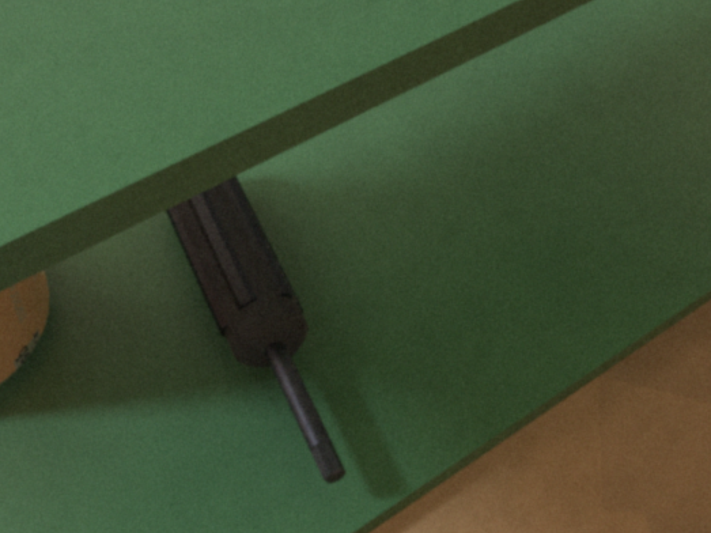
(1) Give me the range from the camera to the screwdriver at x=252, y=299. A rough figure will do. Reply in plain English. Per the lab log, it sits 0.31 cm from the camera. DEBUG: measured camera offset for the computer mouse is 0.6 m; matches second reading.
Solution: It looks closer to 0.31 m, so I'd double-check that 0.31 cm.
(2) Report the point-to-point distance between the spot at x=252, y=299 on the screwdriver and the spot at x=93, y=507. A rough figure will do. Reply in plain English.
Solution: About 0.07 m apart.
